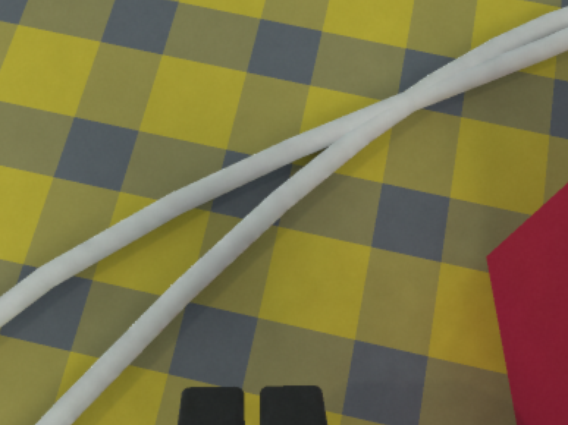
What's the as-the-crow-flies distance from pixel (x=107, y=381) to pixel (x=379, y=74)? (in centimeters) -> 9.3 cm
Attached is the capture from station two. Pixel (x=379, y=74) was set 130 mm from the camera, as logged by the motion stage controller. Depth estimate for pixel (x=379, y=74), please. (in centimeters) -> 13 cm
